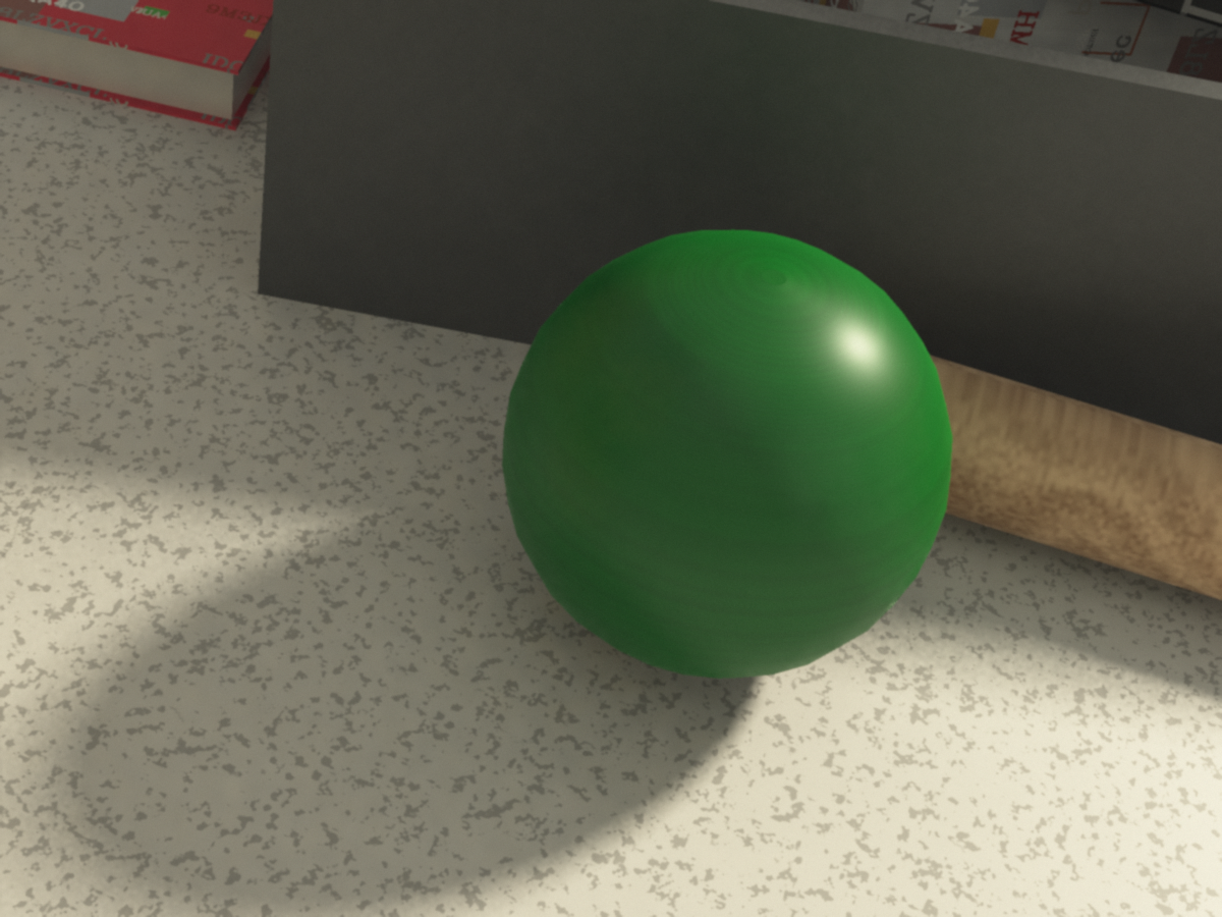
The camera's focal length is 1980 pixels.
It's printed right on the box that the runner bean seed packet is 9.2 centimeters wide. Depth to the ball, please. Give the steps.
Real span ≈ 6.4 cm
Edges: (532, 561), (923, 344)
Span in pixels = √((923 - 532)² + (561 - 344)²) = 447 px
Depth = focal length × real span / span in pixels = 1980 × 6.4 / 447 = 28.3 cm
